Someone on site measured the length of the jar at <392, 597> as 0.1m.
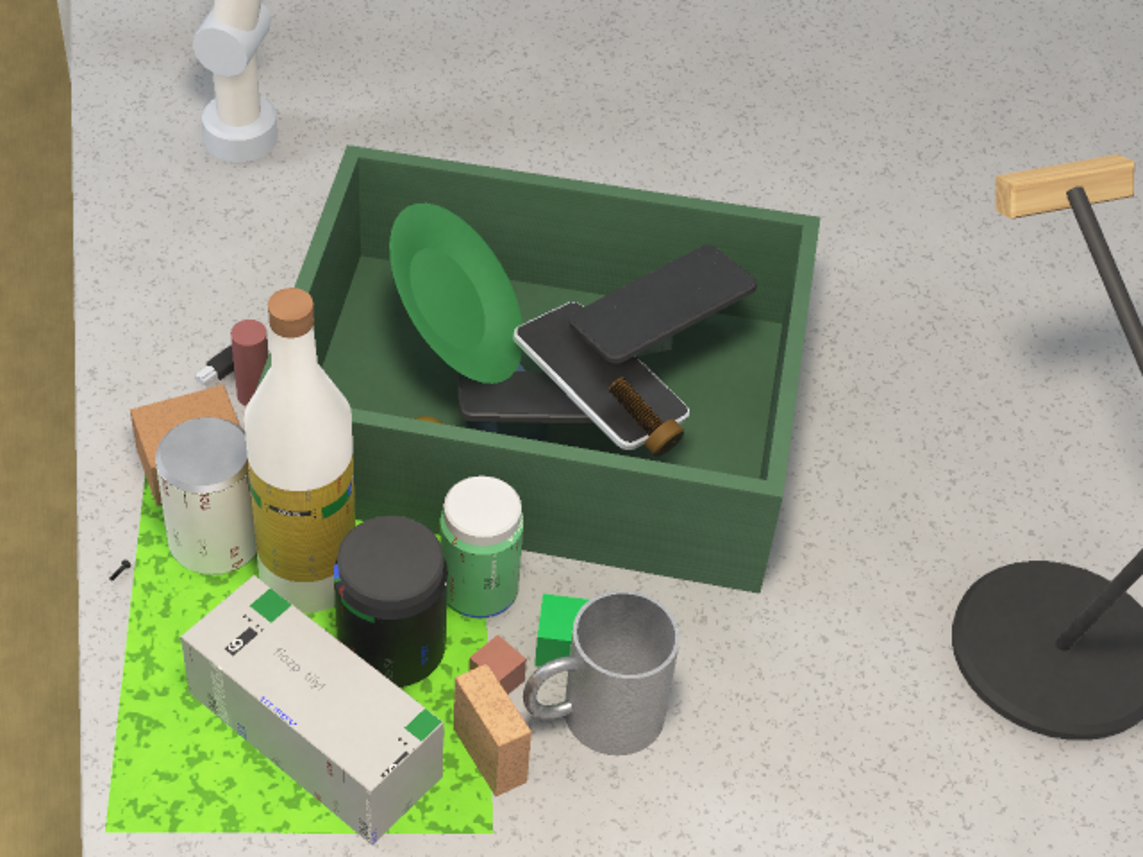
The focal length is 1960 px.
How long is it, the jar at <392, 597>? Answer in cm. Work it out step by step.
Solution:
Actual size = 10.0 cm (as stated)
There's nothing to calculate: the length is 10.0 cm.
